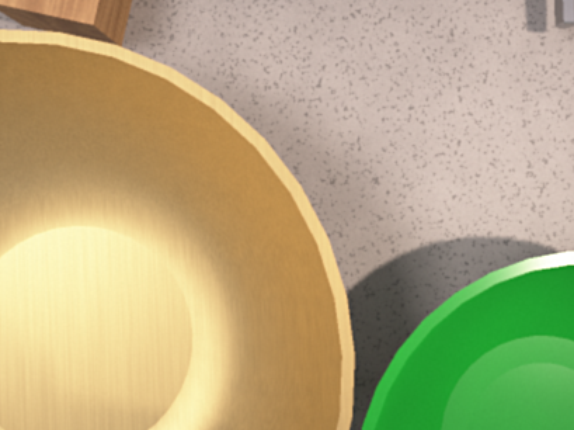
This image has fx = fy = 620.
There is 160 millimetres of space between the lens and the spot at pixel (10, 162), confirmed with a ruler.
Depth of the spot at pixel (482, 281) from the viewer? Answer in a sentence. The camera is 128 millimetres from the spot at pixel (482, 281).
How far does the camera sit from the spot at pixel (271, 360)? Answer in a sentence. The depth is 152 millimetres.
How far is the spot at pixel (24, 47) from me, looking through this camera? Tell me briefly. 133 millimetres from the camera.
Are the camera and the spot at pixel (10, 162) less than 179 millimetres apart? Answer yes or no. yes
